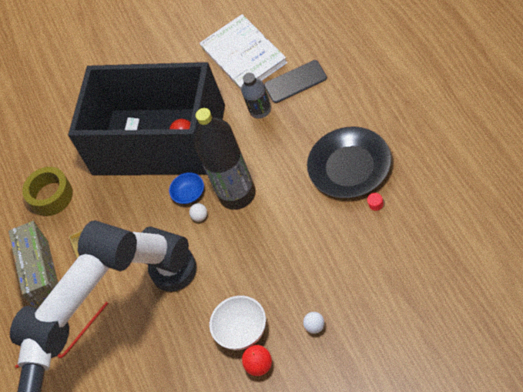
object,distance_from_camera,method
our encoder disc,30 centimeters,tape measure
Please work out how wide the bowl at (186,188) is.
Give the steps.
Distance ≈ 262.0 cm
Edge pixels: (169, 188), (202, 188)
Size in the image = 202 − 169 = 33 px
Focal length ≈ 1140 px
Actual size = distance × size in the image / focal length = 262.0 × 33 / 1140 = 7.6 cm
